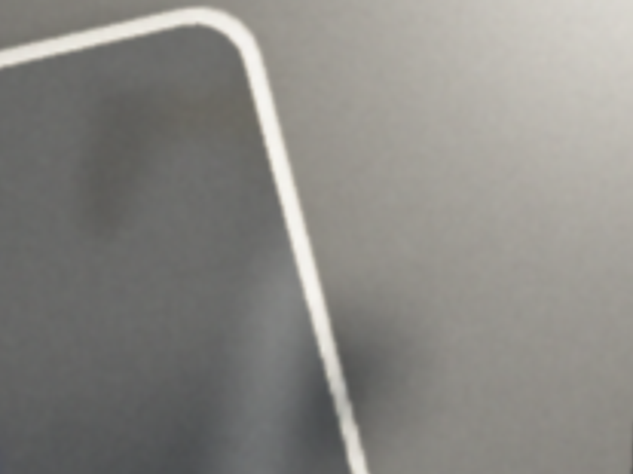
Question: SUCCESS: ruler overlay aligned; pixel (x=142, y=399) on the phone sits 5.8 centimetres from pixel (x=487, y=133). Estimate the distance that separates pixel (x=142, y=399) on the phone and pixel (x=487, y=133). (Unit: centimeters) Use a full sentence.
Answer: The straight-line distance between pixel (x=142, y=399) on the phone and pixel (x=487, y=133) is 5.8 cm.

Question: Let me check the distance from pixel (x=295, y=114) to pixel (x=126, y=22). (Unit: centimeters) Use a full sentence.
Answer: Going straight from pixel (x=295, y=114) to pixel (x=126, y=22) covers 2.4 cm.

